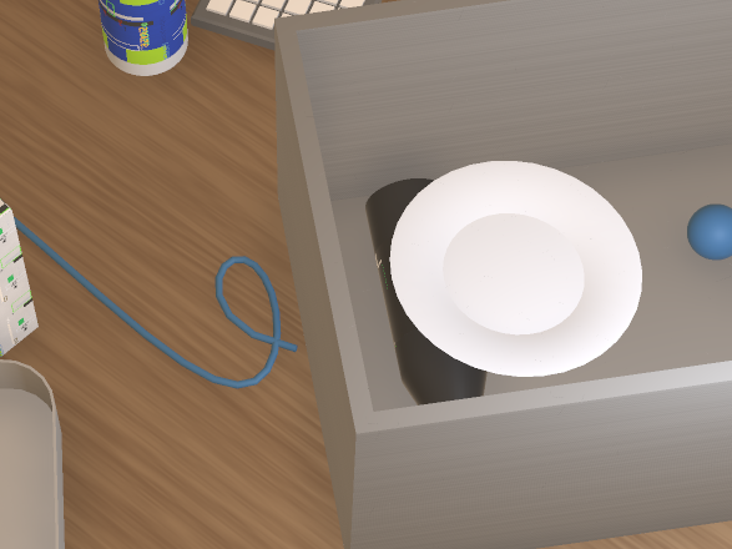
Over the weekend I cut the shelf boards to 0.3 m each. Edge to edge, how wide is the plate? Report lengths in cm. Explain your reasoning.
Depth ≈ 143.5 cm
Opposite edges: (390, 268), (641, 268)
Span in pixels = 641 − 390 = 251 px
Focal length ≈ 2120 px
Physical span = depth × span in pixels ÷ focal length = 143.5 × 251 ÷ 2120 = 17.0 cm
